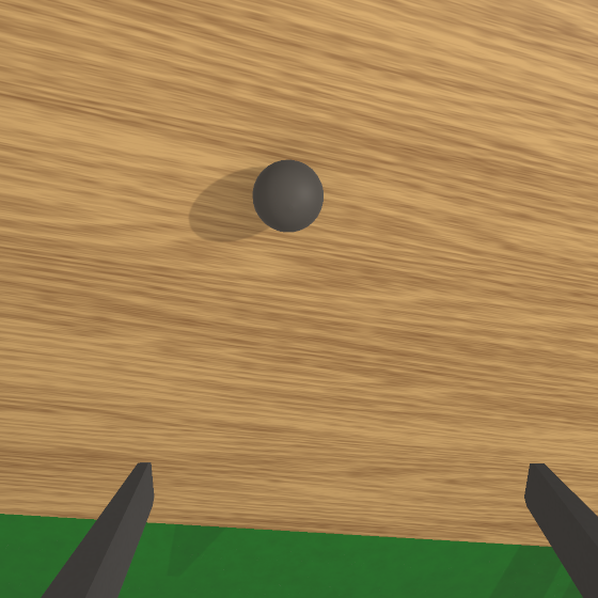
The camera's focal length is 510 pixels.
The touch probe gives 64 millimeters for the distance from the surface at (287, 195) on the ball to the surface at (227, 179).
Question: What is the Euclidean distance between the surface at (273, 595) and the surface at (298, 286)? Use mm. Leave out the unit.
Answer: 2379

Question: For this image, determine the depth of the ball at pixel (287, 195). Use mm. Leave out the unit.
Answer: 335

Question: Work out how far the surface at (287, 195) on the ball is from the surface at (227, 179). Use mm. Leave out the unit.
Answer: 64

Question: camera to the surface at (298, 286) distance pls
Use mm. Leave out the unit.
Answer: 425

